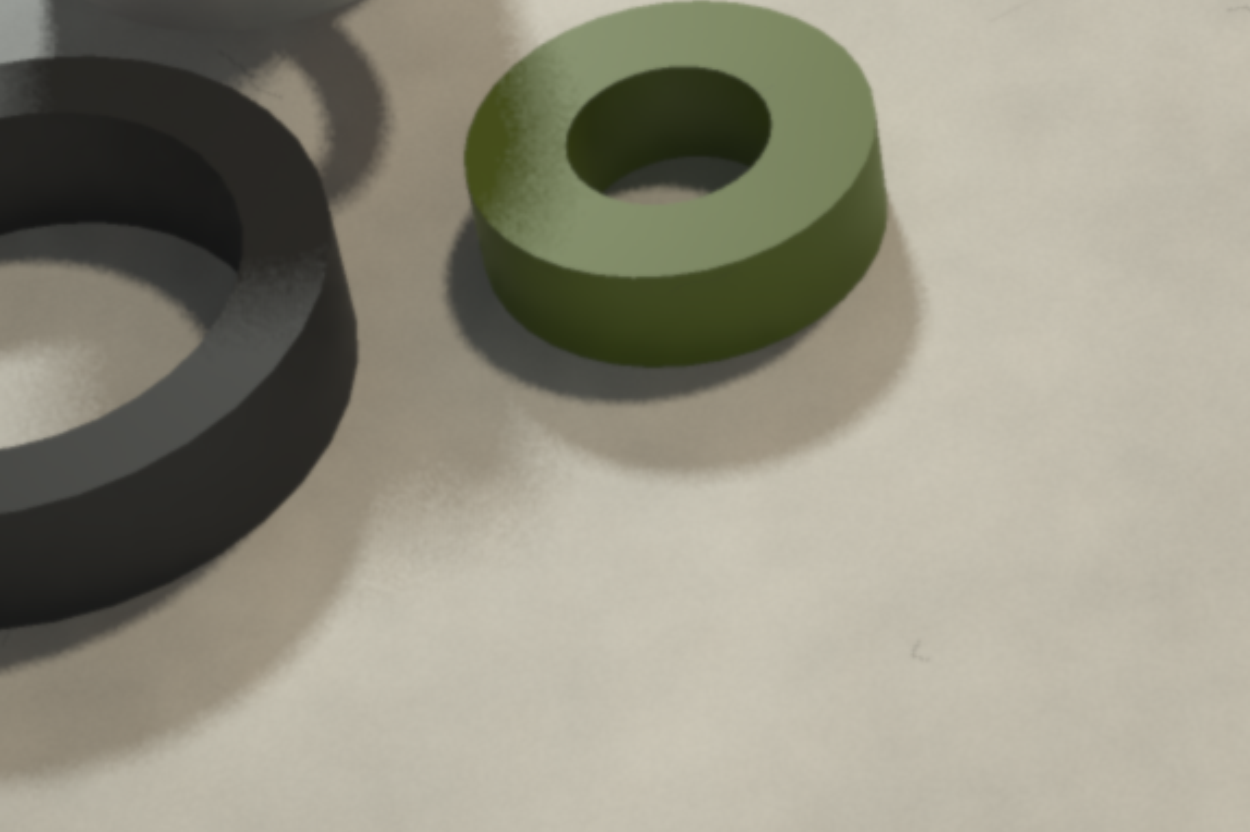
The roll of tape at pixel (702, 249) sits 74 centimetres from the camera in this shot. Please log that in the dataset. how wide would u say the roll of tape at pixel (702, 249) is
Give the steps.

Distance from the camera ≈ 74.0 cm (from the question)
Opposite edges: (473, 213), (880, 155)
Size in the image = √((880 − 473)² + (213 − 155)²) = 411 px
Focal length ≈ 4620 px
True size = distance from the camera × size in the image / focal length = 74.0 × 411 / 4620 = 6.6 cm
